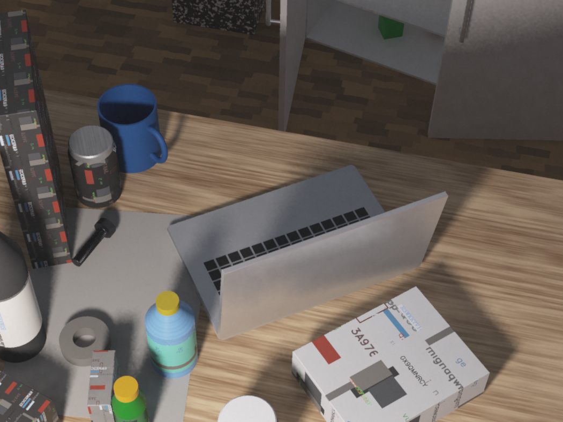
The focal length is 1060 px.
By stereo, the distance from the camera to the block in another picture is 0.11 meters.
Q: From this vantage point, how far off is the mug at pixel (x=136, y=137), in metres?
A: Maybe 1.61 meters.
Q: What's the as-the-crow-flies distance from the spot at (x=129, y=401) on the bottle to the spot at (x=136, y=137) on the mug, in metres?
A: That's roughly 0.47 meters.
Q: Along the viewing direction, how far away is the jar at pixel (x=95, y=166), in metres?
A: 1.54 meters.
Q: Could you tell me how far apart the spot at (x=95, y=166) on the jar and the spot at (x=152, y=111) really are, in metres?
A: Roughly 0.13 meters in a straight line.
